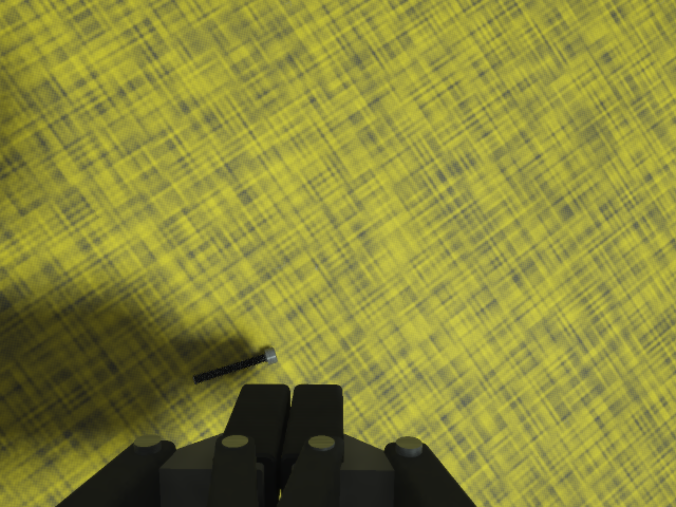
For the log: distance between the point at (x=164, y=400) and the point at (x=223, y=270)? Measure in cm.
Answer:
Roughly 4cm
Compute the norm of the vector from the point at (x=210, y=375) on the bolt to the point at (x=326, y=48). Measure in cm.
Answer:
Roughly 10.2cm
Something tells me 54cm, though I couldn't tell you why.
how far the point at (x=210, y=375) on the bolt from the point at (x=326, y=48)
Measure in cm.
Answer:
Roughly 10.2cm
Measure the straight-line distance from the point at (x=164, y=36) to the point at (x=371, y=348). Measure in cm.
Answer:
Roughly 10.9cm
